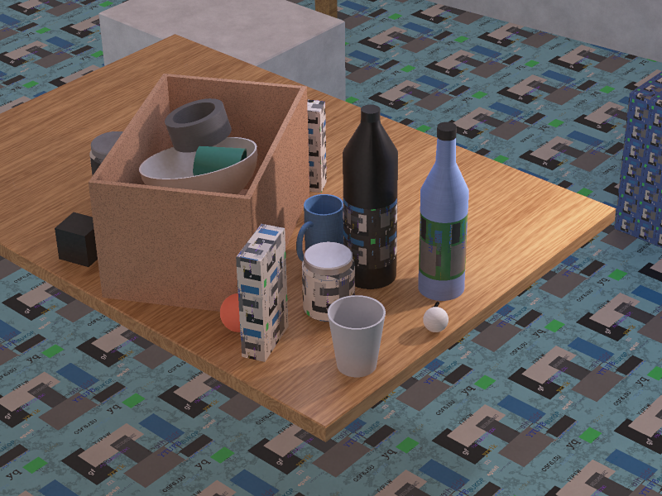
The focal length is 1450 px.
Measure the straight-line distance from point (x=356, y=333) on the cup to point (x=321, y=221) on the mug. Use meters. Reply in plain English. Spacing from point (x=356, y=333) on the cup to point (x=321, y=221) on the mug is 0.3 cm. Roughly 0.3 meters. The 0.3 cm figure must have the wrong number or unit.
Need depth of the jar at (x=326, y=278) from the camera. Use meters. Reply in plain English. Depth: 2.26 meters.
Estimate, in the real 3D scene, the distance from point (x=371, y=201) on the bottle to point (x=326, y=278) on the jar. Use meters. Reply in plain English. 0.14 meters or so.
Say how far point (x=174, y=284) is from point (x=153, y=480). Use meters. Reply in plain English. 1 meter
